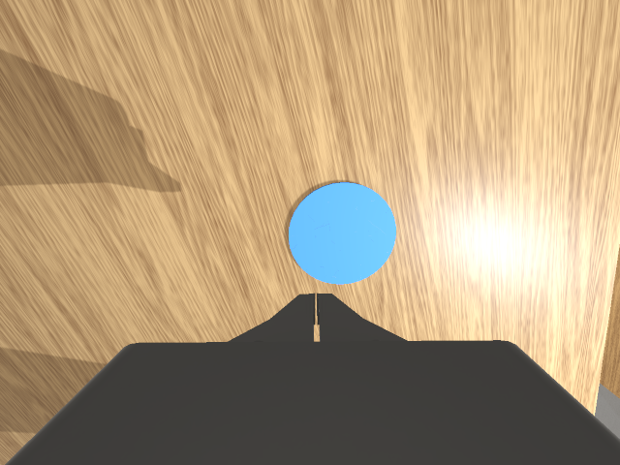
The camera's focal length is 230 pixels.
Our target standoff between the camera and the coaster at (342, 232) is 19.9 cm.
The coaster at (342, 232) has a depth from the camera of 21.8 cm.
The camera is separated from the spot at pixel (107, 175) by 20.5 cm.
